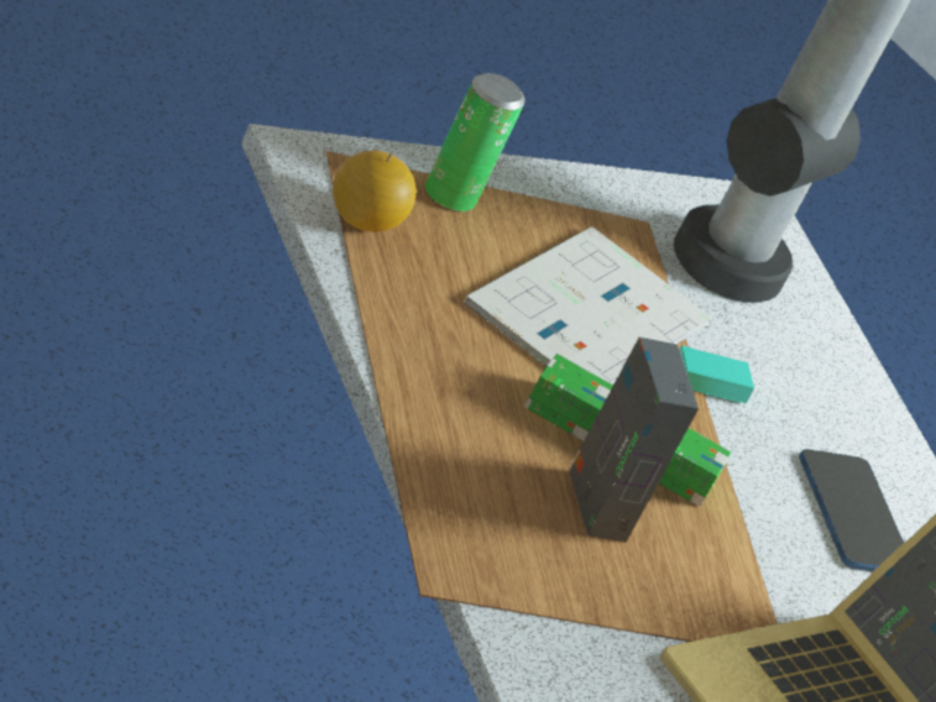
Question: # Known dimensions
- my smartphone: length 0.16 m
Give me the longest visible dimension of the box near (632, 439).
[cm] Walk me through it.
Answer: Depth ≈ 302.1 cm
Edges: (586, 529), (679, 351)
Apparent size = √((679 - 586)² + (529 - 351)²) = 201 px
Focal length ≈ 3480 px
True size = depth × apparent size / focal length = 302.1 × 201 / 3480 = 17.4 cm
